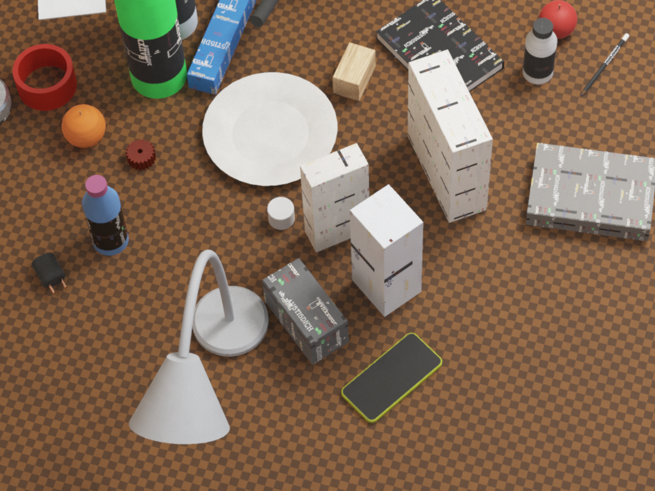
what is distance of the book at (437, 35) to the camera 10 ft
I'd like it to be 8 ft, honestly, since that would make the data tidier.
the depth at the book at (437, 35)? 10 ft
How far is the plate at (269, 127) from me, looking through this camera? 9 ft
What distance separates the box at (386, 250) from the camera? 8 ft
